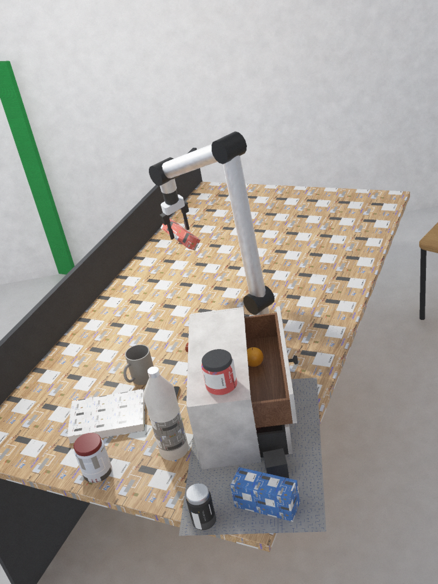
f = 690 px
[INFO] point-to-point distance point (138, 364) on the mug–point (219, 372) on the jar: 0.53 metres
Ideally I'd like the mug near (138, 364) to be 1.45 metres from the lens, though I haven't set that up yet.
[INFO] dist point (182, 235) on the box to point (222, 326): 0.46 metres
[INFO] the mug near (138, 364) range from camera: 2.26 metres
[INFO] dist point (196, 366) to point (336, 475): 1.17 metres
